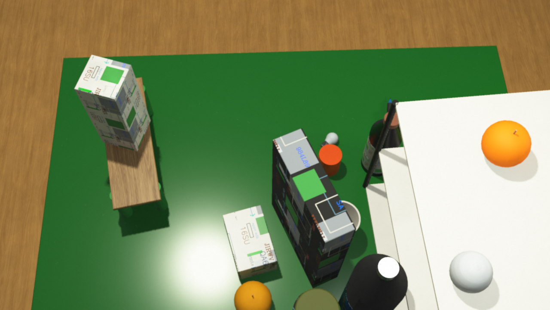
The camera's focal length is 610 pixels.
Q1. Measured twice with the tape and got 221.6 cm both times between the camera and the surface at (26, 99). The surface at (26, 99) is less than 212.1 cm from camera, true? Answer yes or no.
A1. no

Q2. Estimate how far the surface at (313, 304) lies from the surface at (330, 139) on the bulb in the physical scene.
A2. 42.1 cm

